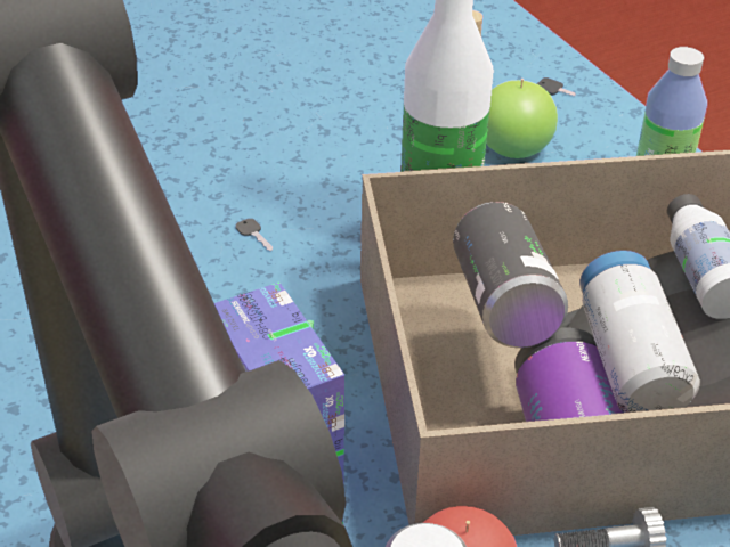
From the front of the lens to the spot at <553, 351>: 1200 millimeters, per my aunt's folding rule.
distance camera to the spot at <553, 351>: 1200 millimeters
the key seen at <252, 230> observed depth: 1513 millimeters
